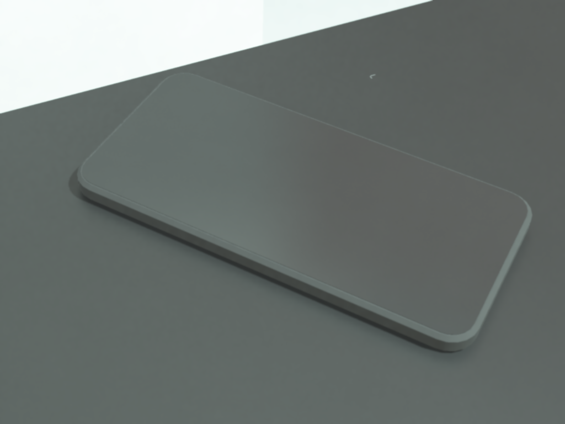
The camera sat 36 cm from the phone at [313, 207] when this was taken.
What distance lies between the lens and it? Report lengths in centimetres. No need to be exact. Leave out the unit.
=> 36
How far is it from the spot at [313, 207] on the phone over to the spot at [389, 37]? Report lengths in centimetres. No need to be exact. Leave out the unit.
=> 12
